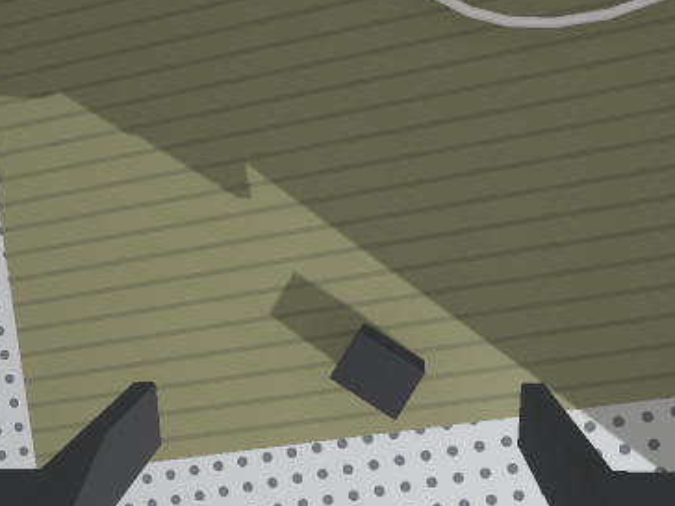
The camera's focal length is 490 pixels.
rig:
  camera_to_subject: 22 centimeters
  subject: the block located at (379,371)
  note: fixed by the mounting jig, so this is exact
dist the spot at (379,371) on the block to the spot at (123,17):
23.1 centimeters
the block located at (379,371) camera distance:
22 centimeters
